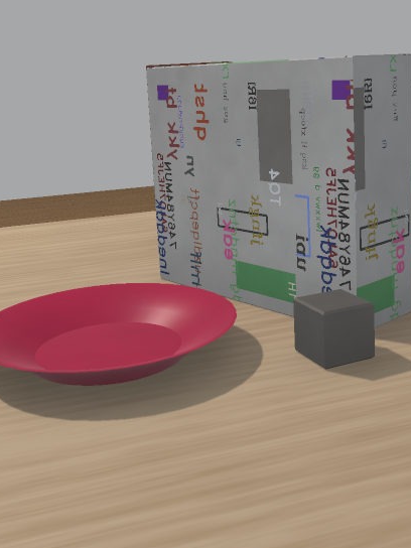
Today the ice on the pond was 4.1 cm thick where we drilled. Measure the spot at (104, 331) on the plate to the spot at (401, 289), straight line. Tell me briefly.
19 cm
